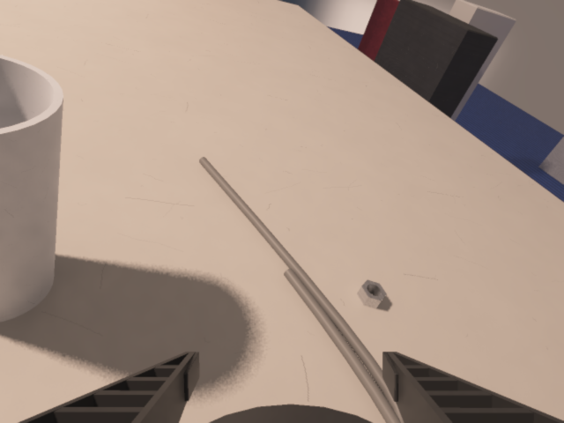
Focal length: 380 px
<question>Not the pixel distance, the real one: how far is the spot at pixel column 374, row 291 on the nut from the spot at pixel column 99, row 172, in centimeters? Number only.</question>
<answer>22</answer>
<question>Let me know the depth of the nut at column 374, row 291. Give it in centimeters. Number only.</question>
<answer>26.5</answer>
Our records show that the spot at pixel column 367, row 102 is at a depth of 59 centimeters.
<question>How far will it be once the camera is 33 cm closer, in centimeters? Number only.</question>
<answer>26</answer>
